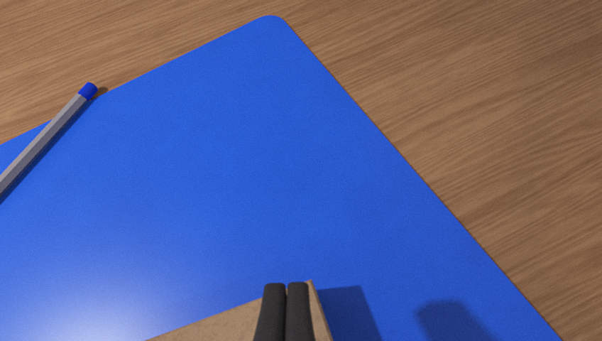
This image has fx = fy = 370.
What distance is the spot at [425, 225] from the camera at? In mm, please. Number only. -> 180
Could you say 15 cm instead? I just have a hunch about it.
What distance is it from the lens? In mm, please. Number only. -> 180
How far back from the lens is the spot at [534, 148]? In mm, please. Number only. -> 194
